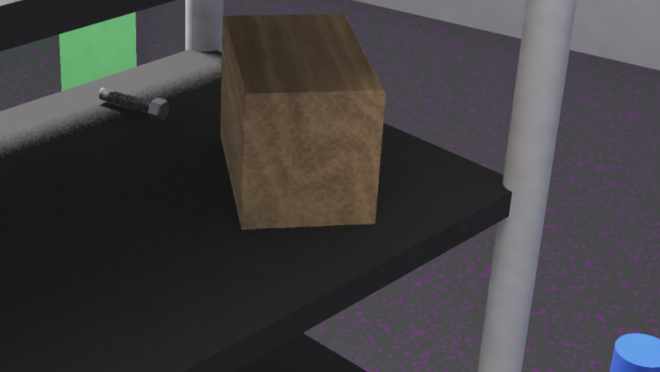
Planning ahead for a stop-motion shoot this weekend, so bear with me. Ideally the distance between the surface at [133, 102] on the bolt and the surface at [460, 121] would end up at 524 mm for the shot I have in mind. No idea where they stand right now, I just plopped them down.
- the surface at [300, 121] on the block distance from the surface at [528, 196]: 114 mm
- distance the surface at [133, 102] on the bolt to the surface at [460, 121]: 2724 mm
